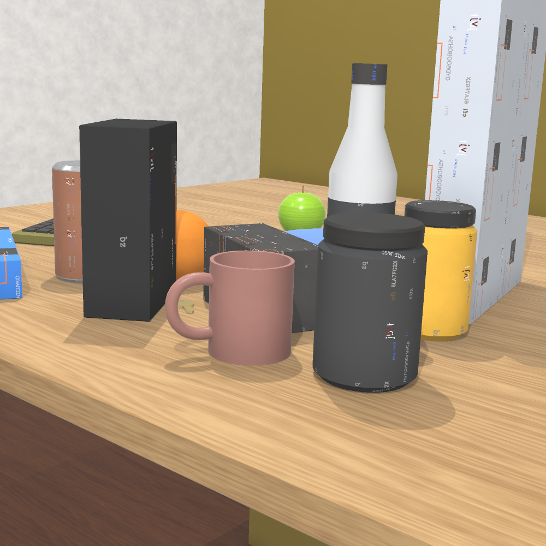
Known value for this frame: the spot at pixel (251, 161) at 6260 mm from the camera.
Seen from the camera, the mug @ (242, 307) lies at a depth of 795 mm.
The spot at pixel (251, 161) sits 6260 mm from the camera.
